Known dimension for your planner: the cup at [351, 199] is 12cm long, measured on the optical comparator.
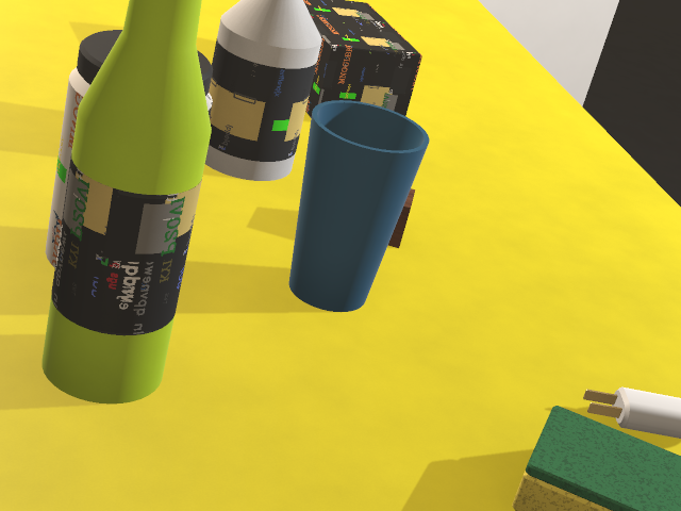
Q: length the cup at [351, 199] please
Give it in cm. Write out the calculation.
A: Physical span ≈ 12.0 cm, as given
There's nothing to calculate: the length is 12.0 cm.
